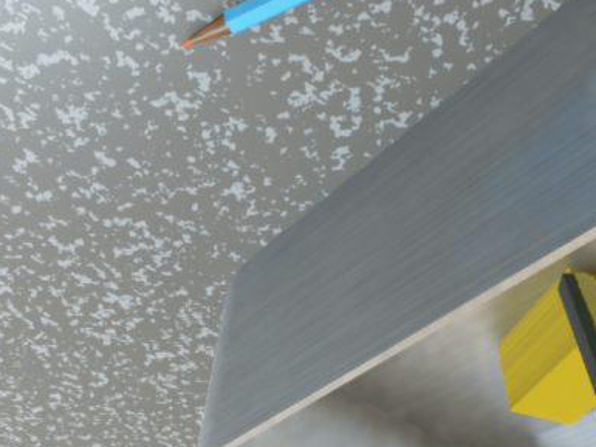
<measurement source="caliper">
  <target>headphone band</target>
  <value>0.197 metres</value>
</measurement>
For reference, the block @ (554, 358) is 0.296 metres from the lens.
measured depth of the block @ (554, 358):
0.296 metres
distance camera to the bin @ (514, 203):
0.187 metres
